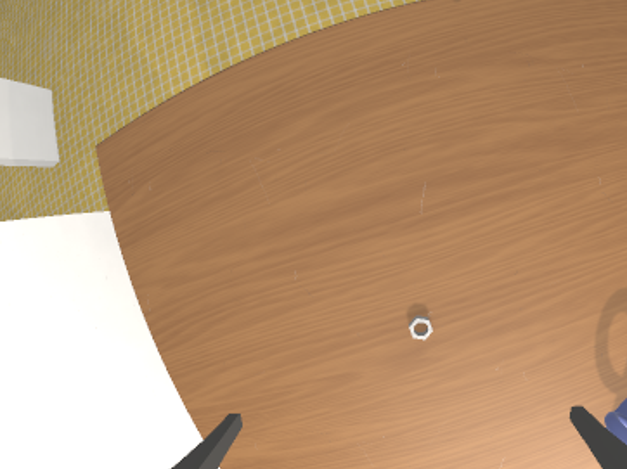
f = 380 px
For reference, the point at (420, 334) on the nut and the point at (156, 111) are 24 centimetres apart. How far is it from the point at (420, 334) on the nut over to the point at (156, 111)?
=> 24 centimetres
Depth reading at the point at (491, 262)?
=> 21.5 centimetres
